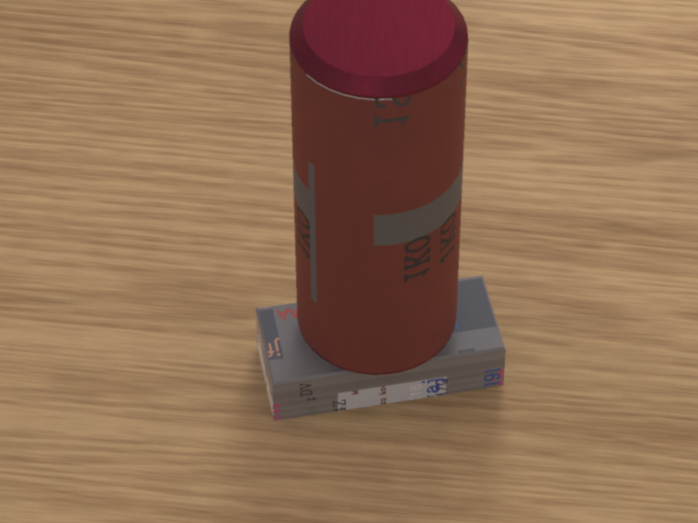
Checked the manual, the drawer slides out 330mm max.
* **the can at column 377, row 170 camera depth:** 744mm
